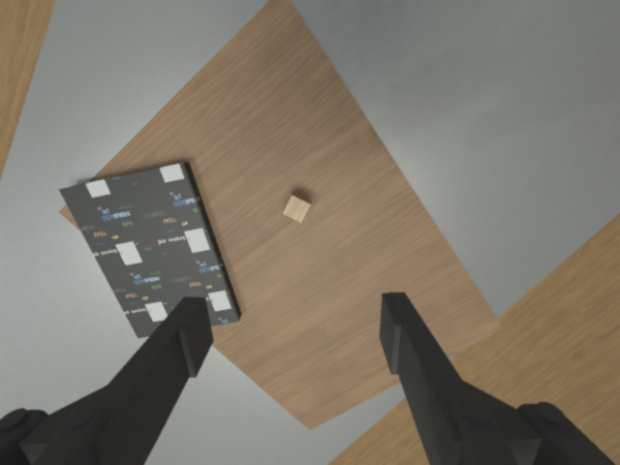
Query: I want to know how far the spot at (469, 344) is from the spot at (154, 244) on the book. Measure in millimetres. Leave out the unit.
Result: 370
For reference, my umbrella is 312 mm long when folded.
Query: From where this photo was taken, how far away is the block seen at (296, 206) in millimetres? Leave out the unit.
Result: 249
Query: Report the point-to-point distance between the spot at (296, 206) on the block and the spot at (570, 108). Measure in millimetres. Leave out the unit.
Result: 254
